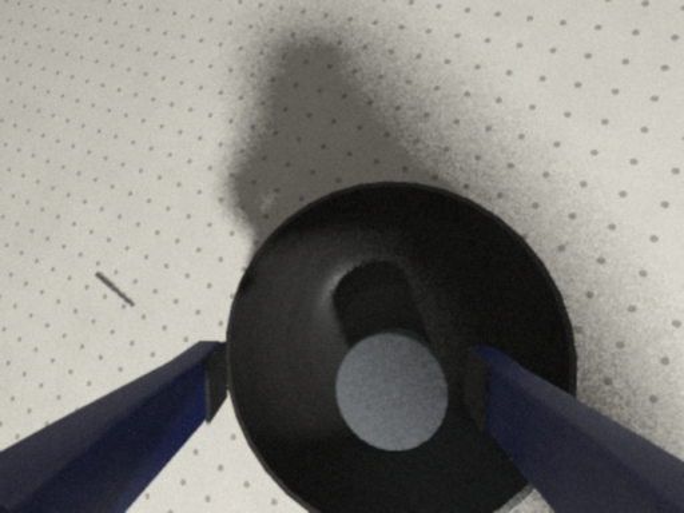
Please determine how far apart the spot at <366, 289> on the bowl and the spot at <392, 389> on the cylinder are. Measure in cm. 8.8 cm
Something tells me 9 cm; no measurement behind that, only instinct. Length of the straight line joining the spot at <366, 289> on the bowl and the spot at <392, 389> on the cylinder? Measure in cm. 8.8 cm
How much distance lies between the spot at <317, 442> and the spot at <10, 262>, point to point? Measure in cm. 34.8 cm
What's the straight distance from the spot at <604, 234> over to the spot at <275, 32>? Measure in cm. 30.6 cm
